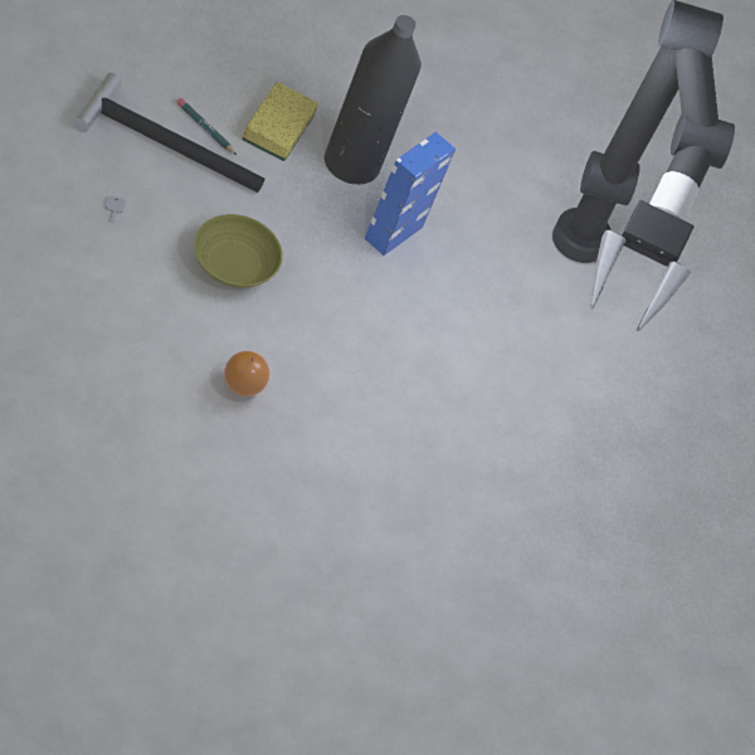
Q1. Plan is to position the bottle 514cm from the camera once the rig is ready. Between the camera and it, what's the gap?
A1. Somewhere near 438cm.

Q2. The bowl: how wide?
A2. Roughly 12cm.

